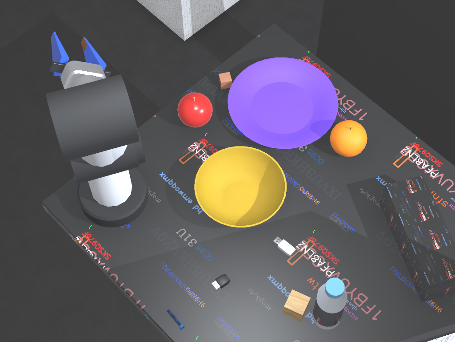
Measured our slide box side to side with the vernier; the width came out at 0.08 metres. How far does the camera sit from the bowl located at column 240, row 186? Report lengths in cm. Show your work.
Actual size ≈ 16.5 cm
Endpoints: (194, 187), (286, 187)
Apparent size = 286 − 194 = 92 px
Focal length ≈ 810 px
Depth = focal length × actual size / apparent size = 810 × 16.5 / 92 = 145.3 cm
